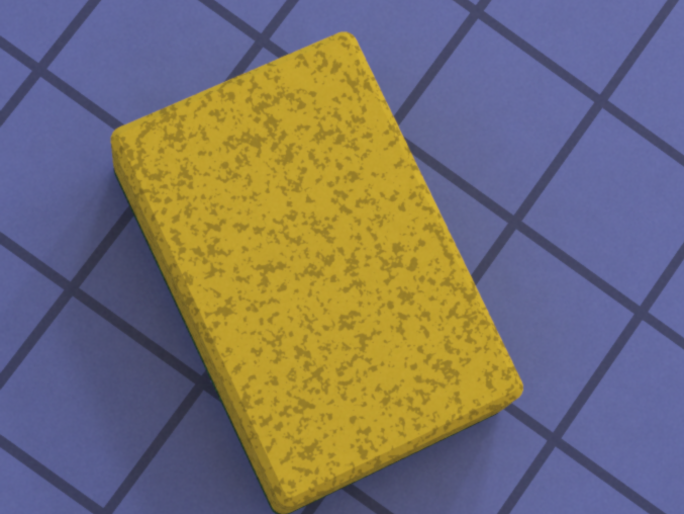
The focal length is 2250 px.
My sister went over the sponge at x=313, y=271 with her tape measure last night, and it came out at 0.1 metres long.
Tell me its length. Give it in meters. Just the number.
0.1
